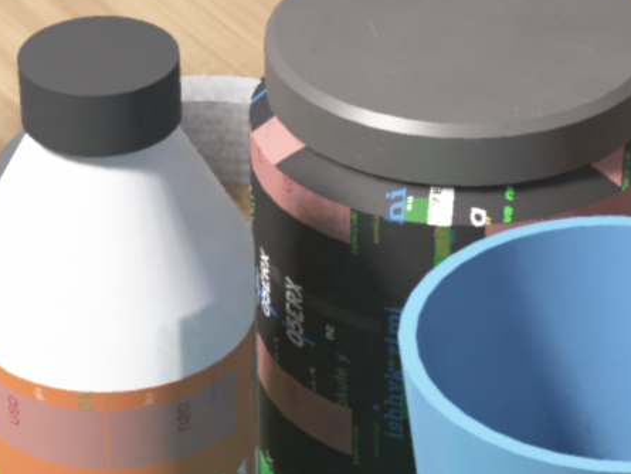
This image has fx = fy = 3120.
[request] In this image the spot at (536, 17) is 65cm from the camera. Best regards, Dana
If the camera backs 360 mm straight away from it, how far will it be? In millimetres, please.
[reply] 1010 mm
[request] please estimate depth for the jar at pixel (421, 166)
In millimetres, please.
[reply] 618 mm
